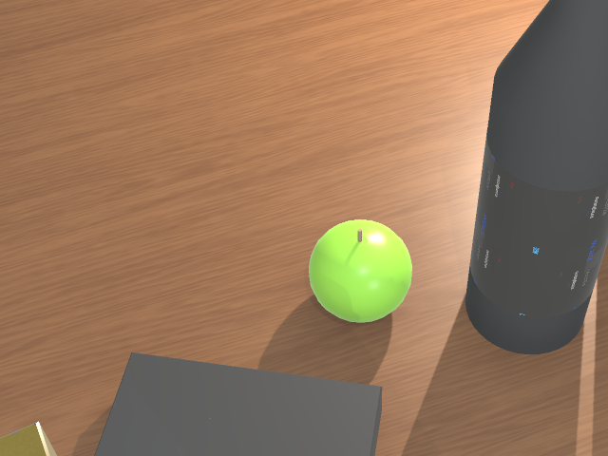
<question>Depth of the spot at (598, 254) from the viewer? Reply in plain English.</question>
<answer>Its depth is about 532 mm.</answer>
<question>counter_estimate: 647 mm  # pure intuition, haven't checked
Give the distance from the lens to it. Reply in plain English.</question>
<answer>The spot at (598, 254) sits about 532 mm away.</answer>
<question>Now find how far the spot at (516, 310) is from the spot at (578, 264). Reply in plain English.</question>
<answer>Roughly 52 mm in a straight line.</answer>
